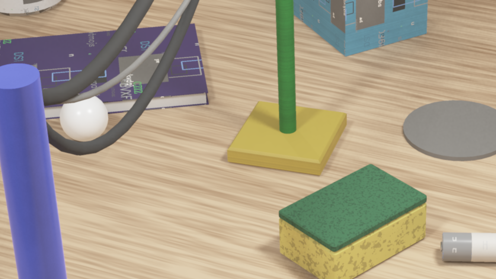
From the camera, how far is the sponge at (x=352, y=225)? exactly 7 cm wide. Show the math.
Real size = 7.0 cm (as stated)
Edge pixels: (332, 183), (374, 265)
Apparent size = √((374 - 332)² + (265 - 183)²) = 92 px
Focal length ≈ 1430 px
Distance from the camera = focal length × real size / apparent size = 1430 × 7.0 / 92 = 108.8 cm
